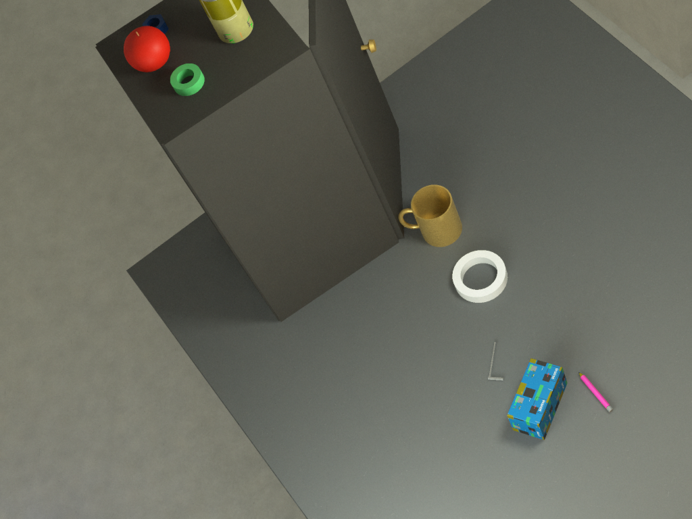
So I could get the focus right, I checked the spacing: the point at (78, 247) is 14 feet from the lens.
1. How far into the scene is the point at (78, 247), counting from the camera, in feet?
14
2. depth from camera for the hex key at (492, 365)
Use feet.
9.2
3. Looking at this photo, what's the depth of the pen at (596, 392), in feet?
8.8
